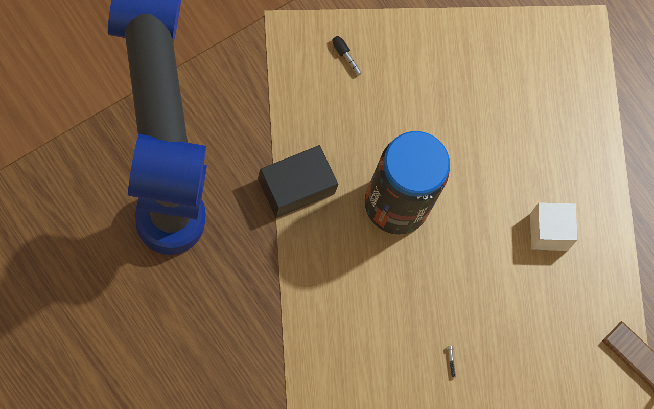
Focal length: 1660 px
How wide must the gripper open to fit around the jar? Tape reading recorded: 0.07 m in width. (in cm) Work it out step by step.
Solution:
Actual size = 7.0 cm (from the question)
Answer: 7.0 cm
